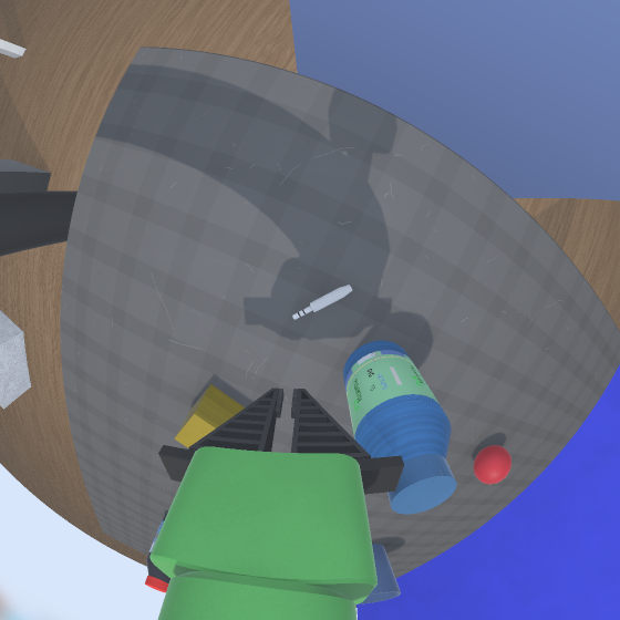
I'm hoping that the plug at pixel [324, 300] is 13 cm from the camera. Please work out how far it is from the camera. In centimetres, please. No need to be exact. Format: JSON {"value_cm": 17}
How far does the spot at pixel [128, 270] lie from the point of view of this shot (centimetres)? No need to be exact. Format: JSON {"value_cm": 17}
